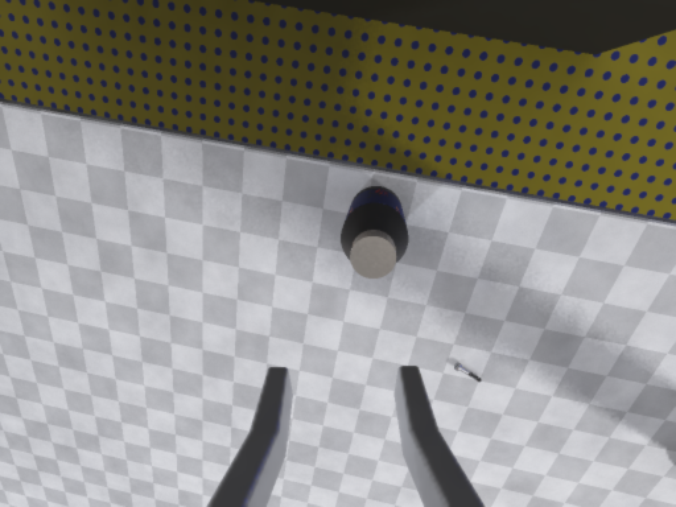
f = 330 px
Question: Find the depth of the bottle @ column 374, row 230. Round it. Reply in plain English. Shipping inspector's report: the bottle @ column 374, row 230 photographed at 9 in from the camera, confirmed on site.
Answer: 9 in from the camera.

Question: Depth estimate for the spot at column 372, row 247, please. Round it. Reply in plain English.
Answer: The camera is 9 in from the spot at column 372, row 247.

